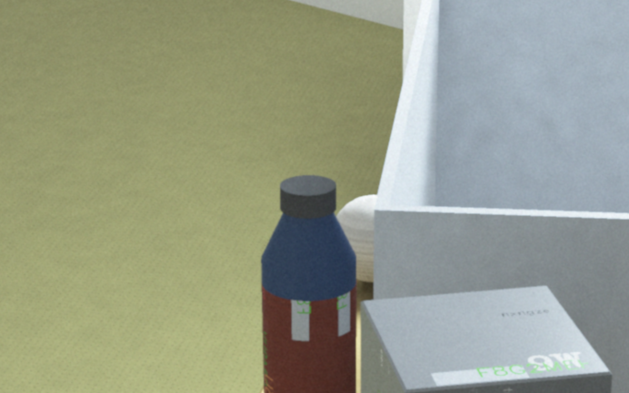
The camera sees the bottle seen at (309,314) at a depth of 902 millimeters.
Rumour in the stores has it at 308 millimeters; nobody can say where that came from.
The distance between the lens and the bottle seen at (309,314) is 902 millimeters.
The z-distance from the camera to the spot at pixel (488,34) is 1027 millimeters.
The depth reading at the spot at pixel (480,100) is 1043 millimeters.
